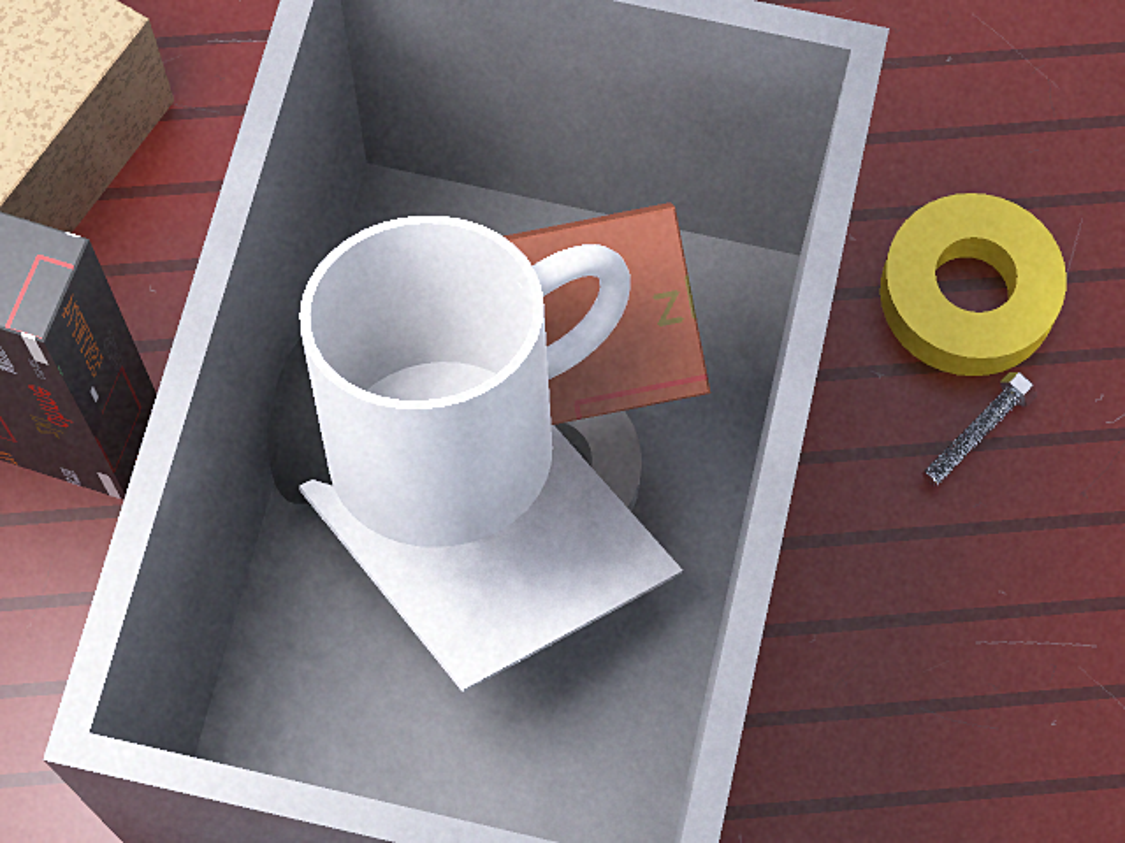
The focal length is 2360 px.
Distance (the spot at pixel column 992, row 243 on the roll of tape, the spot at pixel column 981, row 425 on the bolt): 7.4 cm
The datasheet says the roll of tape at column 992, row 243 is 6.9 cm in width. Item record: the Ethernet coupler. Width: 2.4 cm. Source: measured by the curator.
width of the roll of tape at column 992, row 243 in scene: 6.9 cm
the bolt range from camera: 90.4 cm
